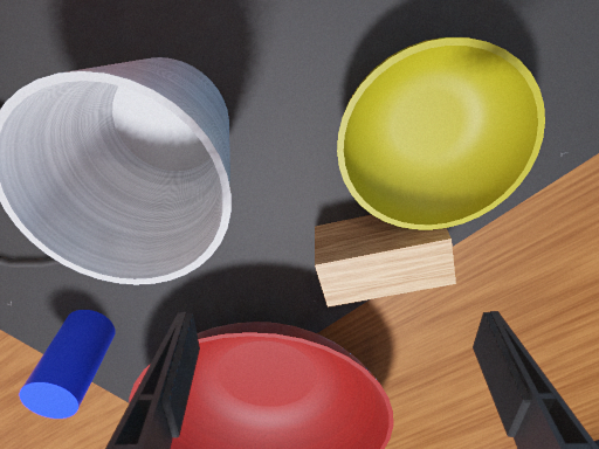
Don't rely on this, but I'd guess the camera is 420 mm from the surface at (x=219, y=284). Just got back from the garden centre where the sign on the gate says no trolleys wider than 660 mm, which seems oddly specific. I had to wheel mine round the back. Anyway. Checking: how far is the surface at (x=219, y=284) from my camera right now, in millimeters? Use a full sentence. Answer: Measured from the camera, the surface at (x=219, y=284) is 303 mm away.
